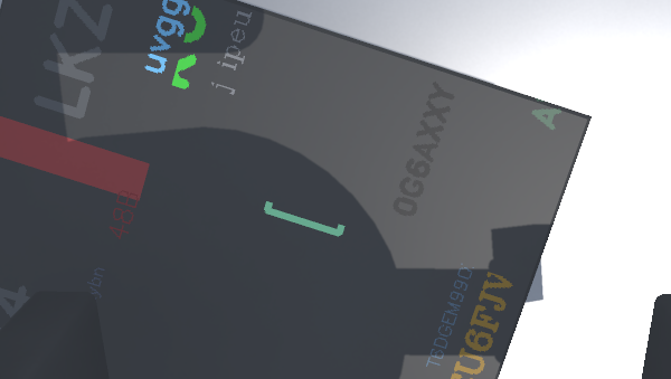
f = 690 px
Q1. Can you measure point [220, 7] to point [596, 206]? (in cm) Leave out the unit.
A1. 9.4

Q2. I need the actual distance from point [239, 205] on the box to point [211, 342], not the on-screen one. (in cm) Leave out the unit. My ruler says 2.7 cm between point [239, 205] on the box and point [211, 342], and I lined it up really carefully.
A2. 2.7

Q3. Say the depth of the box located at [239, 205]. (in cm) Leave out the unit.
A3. 12.9

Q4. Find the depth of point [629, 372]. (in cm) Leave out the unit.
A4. 16.3

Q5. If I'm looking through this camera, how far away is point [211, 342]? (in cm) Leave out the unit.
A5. 13.2

